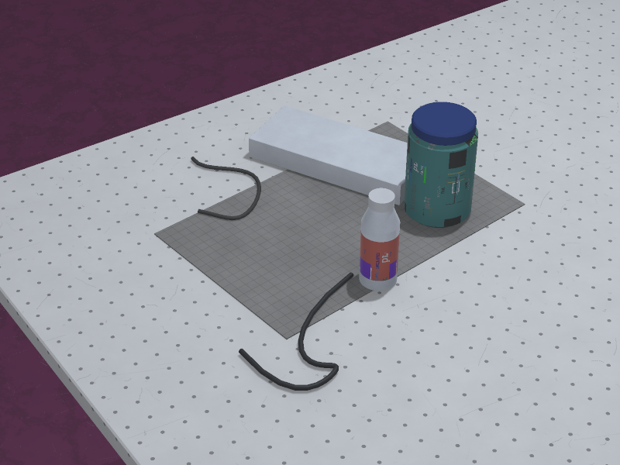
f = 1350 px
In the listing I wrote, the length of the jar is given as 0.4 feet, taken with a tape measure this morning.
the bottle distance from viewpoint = 4 feet
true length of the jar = 0.4 feet
